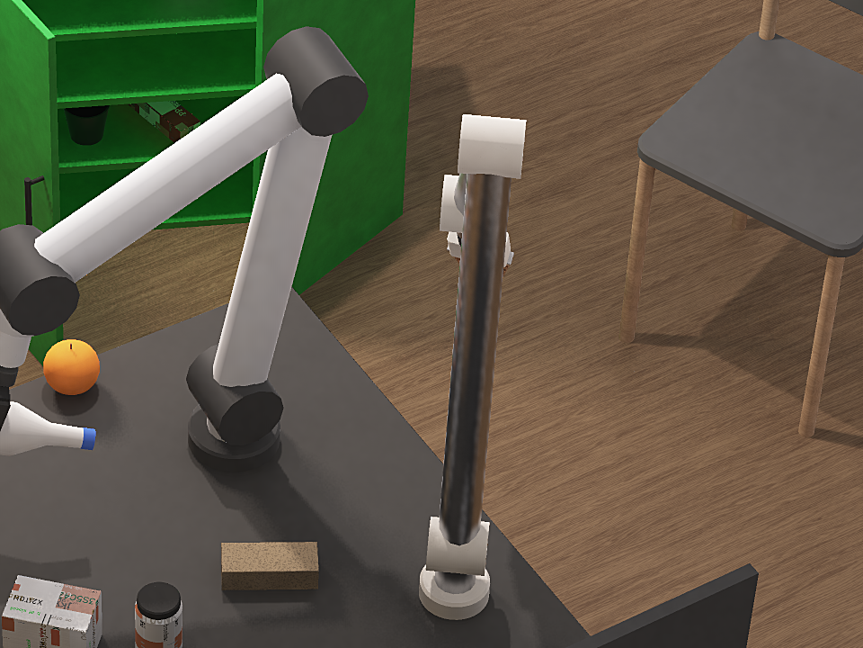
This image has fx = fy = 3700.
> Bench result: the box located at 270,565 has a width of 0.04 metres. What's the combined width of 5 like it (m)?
0.2
